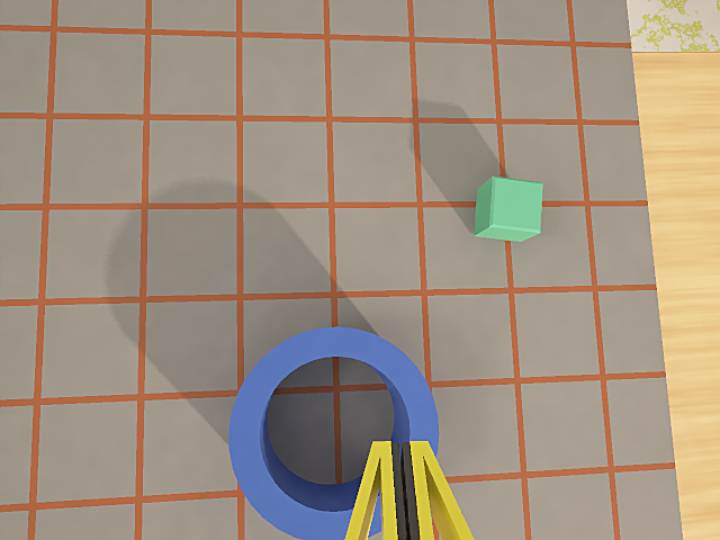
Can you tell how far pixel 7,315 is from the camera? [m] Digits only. 0.297
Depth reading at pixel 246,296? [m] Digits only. 0.313
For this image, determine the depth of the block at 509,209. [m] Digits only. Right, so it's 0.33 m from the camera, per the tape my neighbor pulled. 0.33
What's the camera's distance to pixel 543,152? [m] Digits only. 0.374
